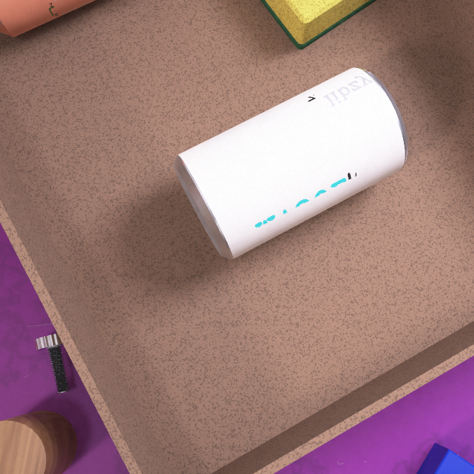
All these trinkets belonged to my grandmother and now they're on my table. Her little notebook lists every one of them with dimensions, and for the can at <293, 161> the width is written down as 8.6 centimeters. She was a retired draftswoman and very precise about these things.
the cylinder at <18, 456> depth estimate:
40.9 centimeters
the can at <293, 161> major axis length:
16.6 centimeters
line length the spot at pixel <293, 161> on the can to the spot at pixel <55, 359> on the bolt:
24.2 centimeters
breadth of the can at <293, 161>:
8.6 centimeters
